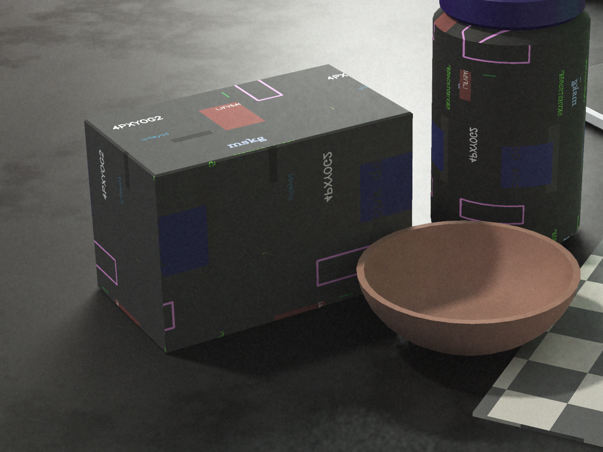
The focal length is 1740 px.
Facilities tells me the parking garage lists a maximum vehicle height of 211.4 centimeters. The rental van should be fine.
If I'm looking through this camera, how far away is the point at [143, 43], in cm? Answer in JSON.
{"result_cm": 103.9}
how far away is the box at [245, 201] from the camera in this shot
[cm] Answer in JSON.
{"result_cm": 69.8}
